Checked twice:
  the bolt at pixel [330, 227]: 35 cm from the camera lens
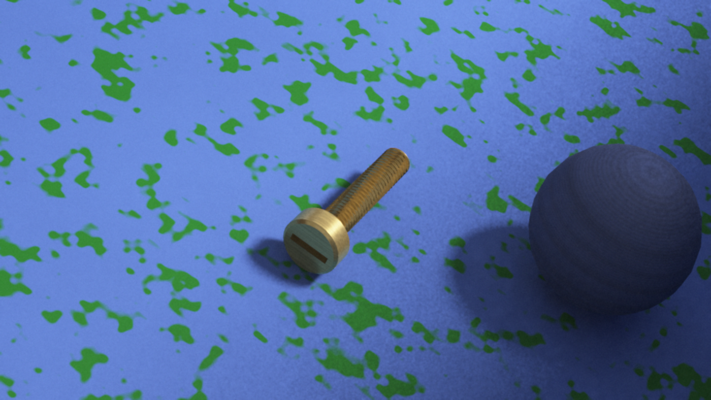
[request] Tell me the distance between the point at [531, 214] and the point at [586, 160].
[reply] ~1.8 cm.
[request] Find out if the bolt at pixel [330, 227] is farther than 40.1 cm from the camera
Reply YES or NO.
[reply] NO.
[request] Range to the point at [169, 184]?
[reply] ~36.1 cm.
